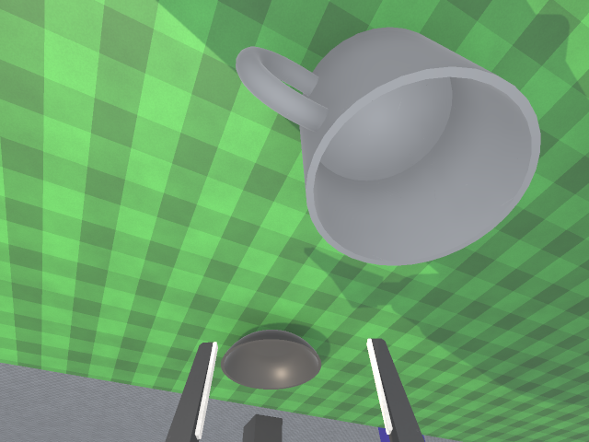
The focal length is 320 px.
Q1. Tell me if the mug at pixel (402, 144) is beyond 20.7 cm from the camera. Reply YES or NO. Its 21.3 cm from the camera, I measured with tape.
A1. YES

